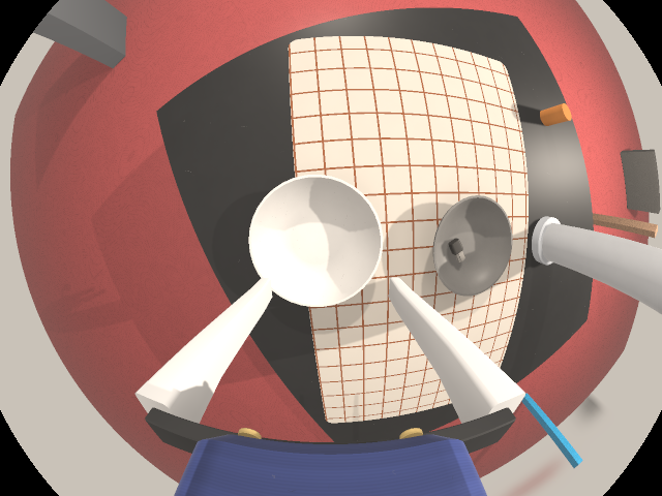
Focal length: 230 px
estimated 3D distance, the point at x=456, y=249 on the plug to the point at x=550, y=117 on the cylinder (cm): 33.7
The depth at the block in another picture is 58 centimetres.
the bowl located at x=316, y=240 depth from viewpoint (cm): 29.8
